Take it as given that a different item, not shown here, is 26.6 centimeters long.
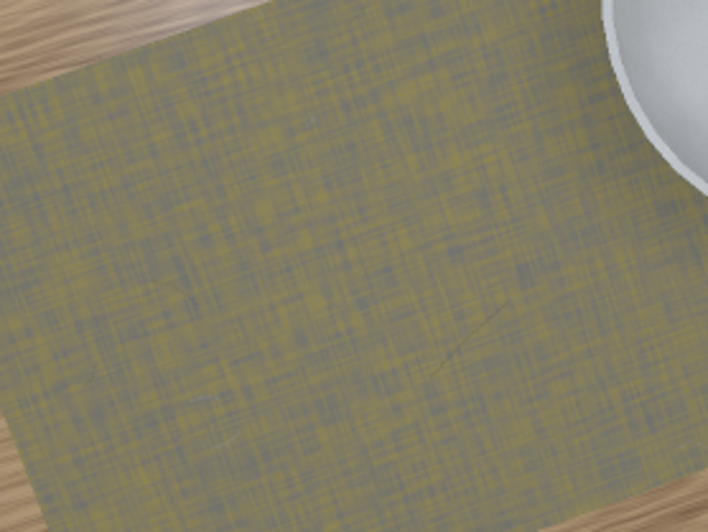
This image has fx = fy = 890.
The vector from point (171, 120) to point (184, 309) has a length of 6.4 centimeters.
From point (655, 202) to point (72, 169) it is 20.3 centimeters.
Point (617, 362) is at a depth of 31.9 centimeters.
